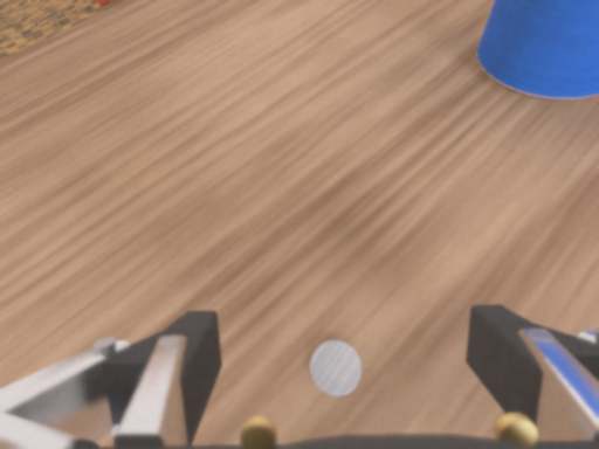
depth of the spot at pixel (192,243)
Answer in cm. 15 cm
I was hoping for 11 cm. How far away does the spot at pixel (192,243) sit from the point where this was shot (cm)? 15 cm
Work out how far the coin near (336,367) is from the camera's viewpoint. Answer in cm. 11 cm
